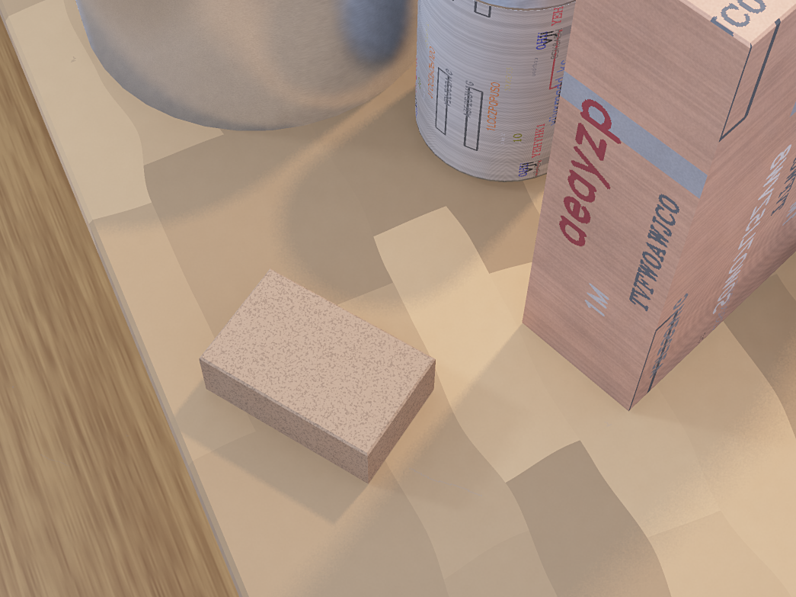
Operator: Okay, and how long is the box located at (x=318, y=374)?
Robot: It measures roughly 7.7 centimetres.
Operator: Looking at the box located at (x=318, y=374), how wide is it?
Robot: Roughly 5.1 centimetres.
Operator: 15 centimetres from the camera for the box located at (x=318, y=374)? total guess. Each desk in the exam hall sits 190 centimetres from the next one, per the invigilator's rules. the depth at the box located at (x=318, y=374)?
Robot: 51.1 centimetres.
